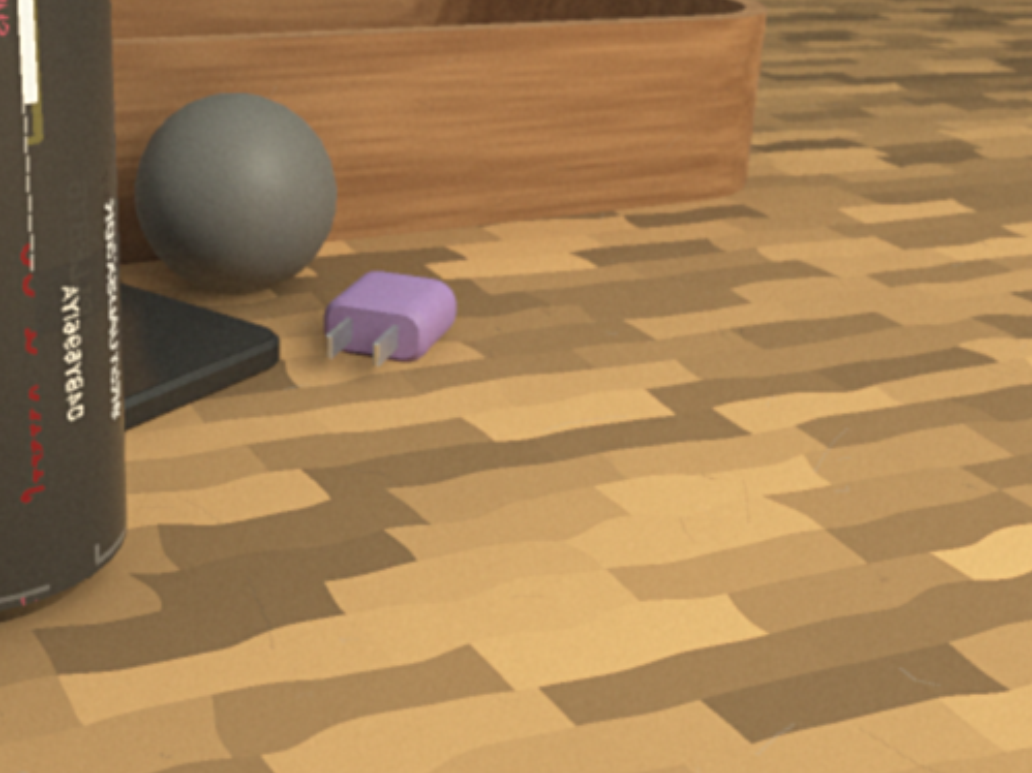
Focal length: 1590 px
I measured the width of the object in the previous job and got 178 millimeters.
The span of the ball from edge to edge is 55 millimeters.
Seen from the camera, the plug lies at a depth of 410 millimeters.
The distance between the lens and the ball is 424 millimeters.
